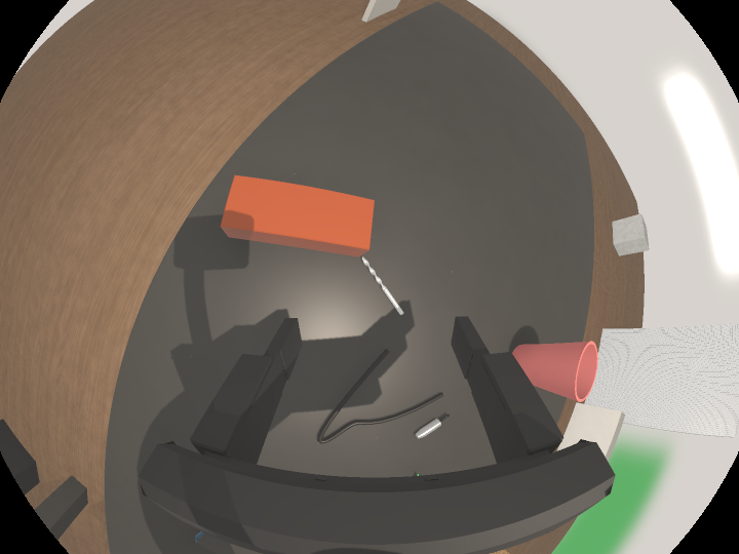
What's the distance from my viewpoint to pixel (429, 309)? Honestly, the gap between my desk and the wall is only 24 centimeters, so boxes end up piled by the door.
24.1 centimeters
